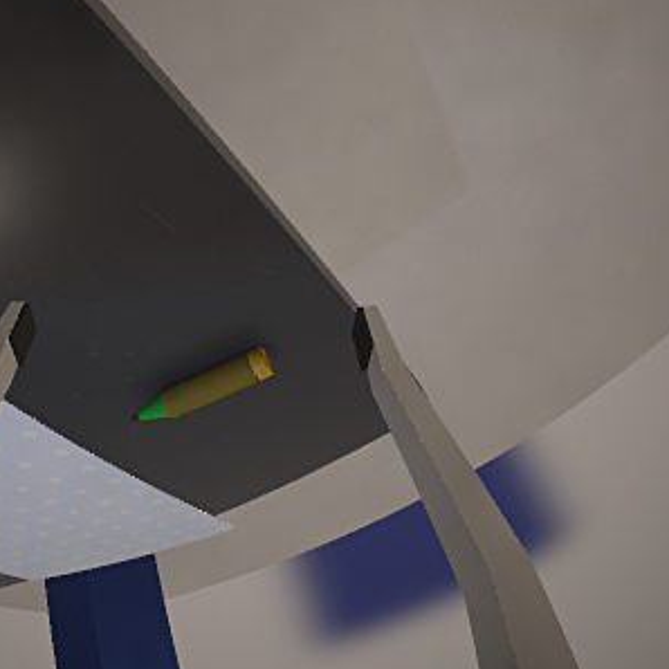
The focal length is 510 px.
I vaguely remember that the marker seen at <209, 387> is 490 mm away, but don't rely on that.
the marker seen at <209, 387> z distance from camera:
271 mm
